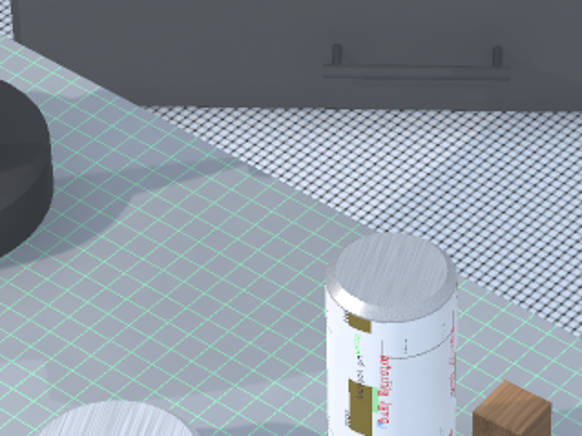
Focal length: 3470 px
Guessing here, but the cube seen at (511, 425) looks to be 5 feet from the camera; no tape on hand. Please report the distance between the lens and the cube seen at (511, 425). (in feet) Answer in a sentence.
It's about 4.8 feet away.
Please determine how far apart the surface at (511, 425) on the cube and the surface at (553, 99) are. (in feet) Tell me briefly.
Roughly 4.2 feet.
